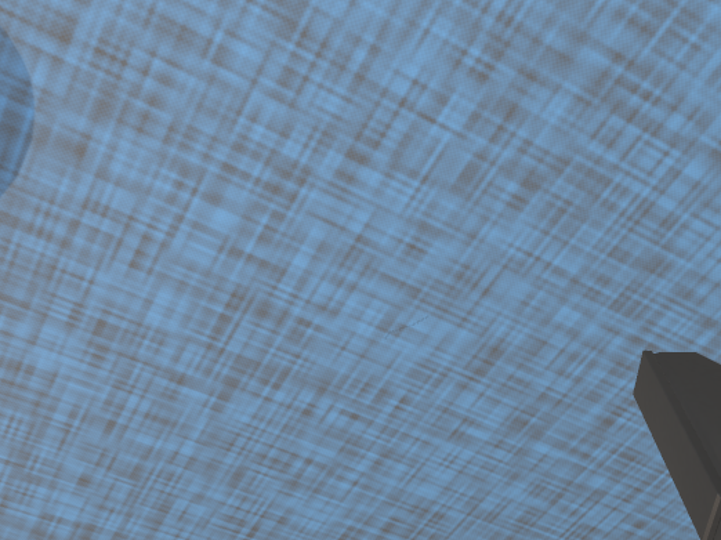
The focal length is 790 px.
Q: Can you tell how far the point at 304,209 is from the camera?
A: Approximately 5.9 in.
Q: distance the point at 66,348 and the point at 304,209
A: Approximately 2.4 in.
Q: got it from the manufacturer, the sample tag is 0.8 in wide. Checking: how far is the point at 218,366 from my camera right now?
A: Approximately 6.7 in.
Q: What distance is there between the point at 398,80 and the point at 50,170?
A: Approximately 2.6 in.
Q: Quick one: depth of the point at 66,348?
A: Approximately 6.5 in.
